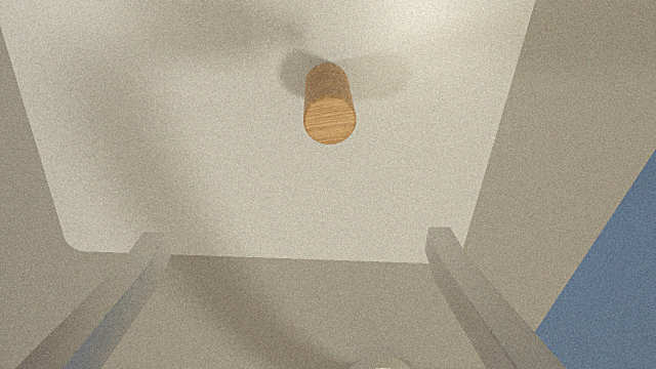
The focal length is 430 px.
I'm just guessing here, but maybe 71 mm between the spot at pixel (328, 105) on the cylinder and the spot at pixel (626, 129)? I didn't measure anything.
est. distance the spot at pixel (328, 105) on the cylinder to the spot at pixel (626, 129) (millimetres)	295
